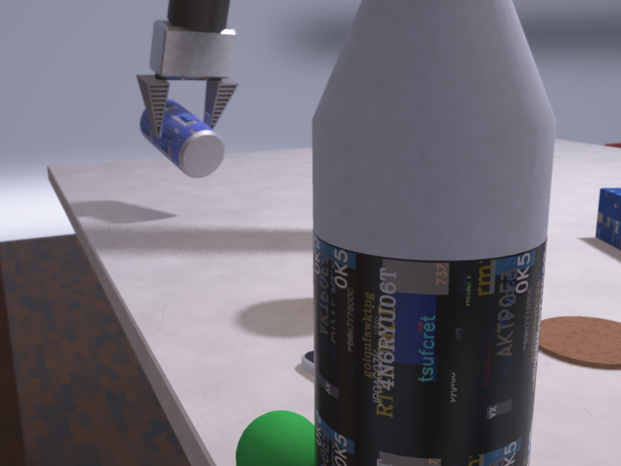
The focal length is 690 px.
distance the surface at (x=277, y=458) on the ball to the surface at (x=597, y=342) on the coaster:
29 cm
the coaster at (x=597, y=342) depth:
50 cm
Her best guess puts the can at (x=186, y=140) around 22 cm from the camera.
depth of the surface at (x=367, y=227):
20 cm
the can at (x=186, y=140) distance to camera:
85 cm
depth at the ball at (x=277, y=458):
31 cm
